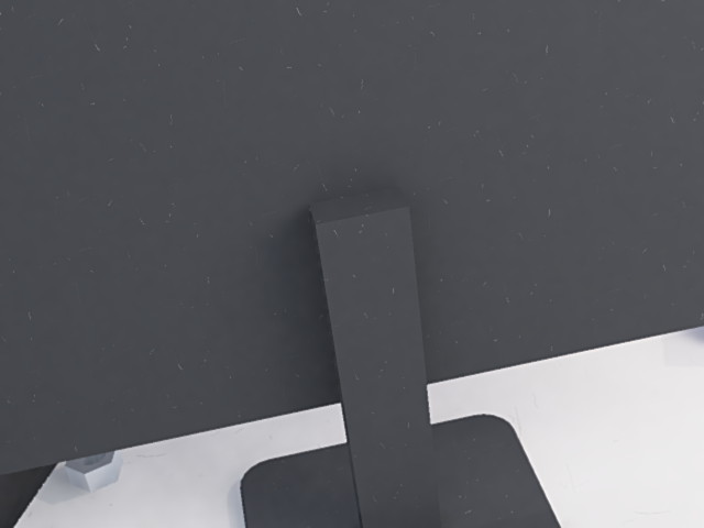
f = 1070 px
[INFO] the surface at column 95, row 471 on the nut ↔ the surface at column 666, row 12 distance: 543 mm
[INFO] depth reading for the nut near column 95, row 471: 841 mm
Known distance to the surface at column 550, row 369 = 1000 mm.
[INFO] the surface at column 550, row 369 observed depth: 1000 mm
